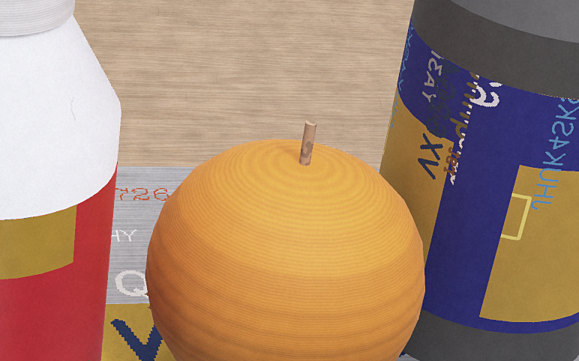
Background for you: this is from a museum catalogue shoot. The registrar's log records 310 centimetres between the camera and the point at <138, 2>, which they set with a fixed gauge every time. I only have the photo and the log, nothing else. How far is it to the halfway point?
155 centimetres
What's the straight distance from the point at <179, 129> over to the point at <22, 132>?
234.2 centimetres
